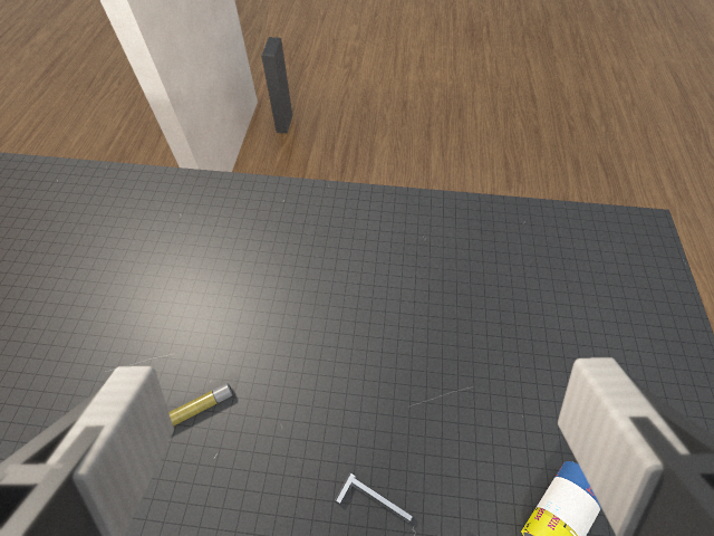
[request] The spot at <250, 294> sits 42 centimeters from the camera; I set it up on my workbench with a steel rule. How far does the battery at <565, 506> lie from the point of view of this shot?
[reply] 29.6 centimeters.
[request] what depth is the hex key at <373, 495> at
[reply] 32.2 centimeters.
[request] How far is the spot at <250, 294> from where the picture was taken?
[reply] 42 centimeters.
